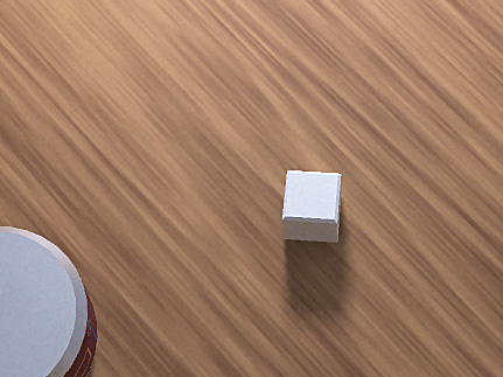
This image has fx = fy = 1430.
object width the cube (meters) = 0.025
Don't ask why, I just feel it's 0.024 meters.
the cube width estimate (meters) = 0.025
